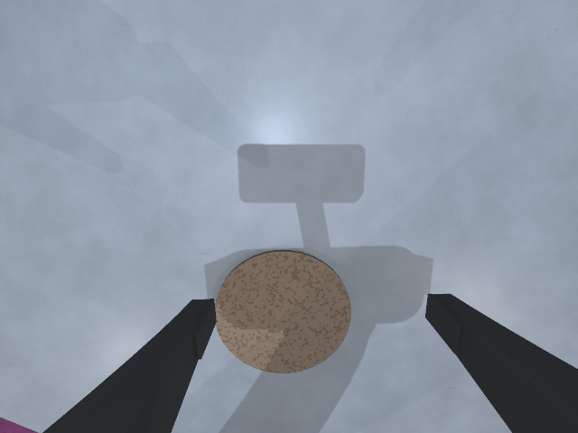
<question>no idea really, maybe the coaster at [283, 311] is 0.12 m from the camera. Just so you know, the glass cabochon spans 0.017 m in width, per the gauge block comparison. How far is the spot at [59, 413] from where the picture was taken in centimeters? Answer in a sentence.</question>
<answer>The camera is 22.7 cm from the spot at [59, 413].</answer>
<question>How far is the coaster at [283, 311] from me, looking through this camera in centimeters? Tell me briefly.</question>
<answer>Looks like 20.4 cm.</answer>
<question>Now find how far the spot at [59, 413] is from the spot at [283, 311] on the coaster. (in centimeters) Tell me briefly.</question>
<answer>About 21 cm.</answer>
